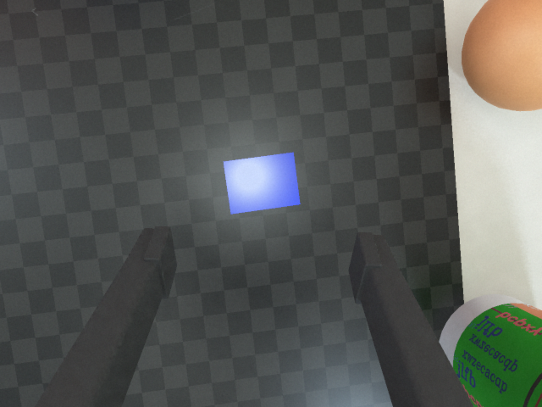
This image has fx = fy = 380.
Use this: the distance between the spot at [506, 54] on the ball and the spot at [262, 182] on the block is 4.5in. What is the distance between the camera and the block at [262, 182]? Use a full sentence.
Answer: The block at [262, 182] is at a depth of 6.9in.
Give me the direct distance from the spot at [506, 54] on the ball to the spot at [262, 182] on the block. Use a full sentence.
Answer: From the spot at [506, 54] on the ball to the spot at [262, 182] on the block it is 4.5in.
